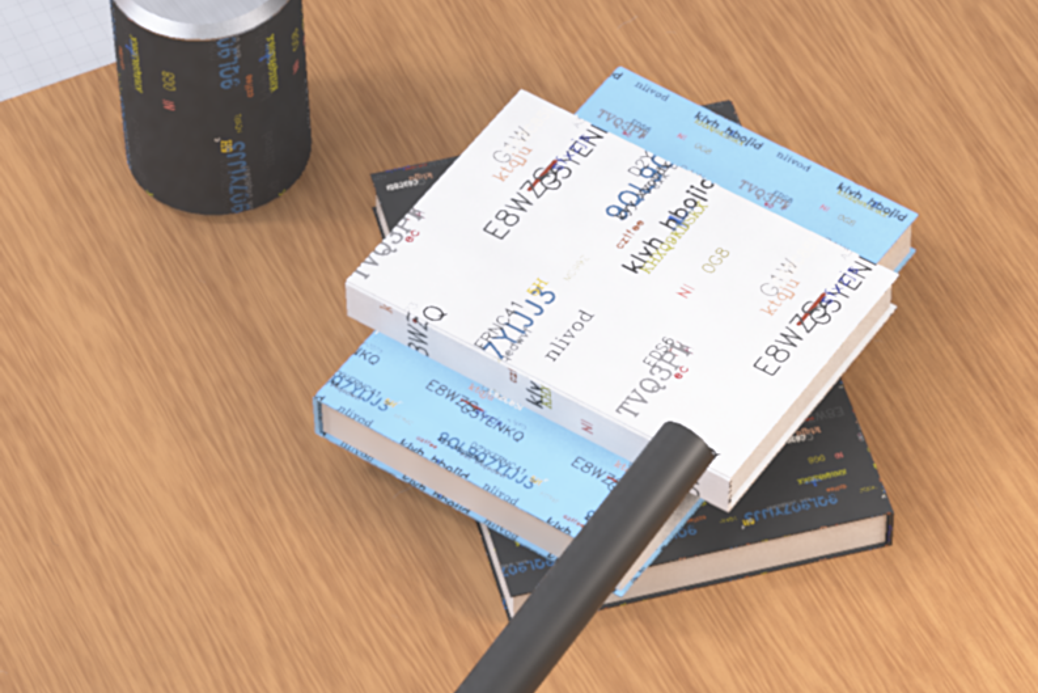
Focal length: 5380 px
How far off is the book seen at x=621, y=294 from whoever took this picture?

Depth: 2.01 metres.

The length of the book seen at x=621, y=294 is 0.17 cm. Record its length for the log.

0.17 cm can't be right. It looks like about 0.17 metres.

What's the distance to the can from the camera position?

Roughly 2.05 metres.

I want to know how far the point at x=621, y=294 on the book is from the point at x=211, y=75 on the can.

It's about 0.18 metres.

